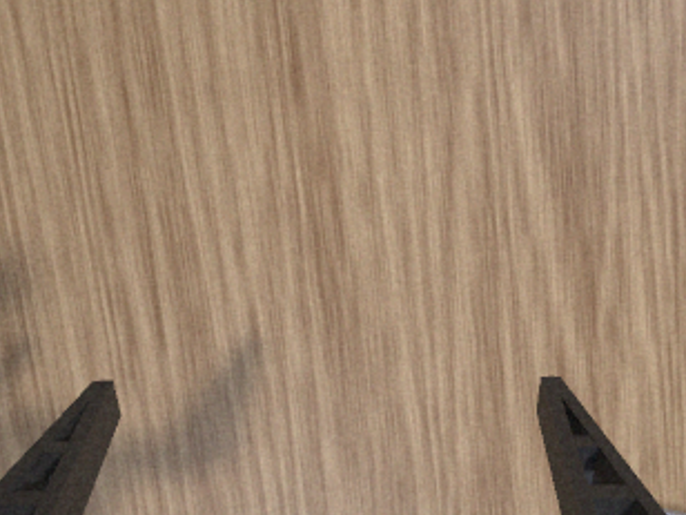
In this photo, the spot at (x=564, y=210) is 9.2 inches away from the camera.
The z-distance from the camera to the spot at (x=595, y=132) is 9 inches.
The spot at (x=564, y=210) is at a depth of 9.2 inches.
